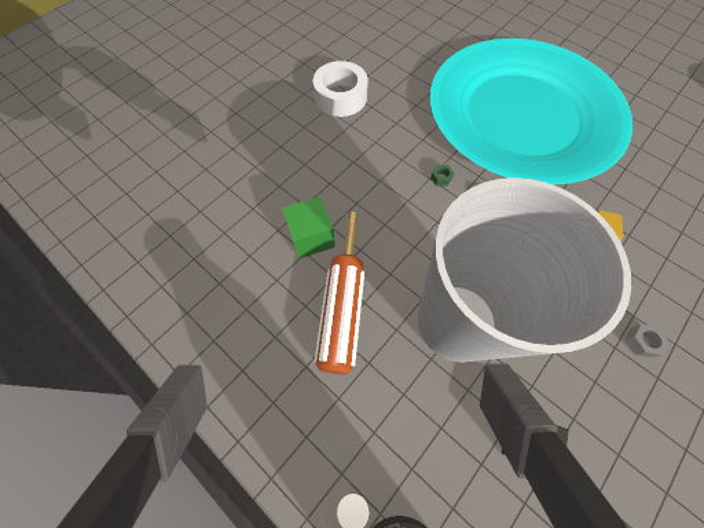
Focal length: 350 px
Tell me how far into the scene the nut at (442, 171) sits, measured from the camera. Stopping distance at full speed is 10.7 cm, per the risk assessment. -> Roughly 29.7 cm
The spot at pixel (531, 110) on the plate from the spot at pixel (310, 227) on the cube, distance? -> Roughly 24.2 cm
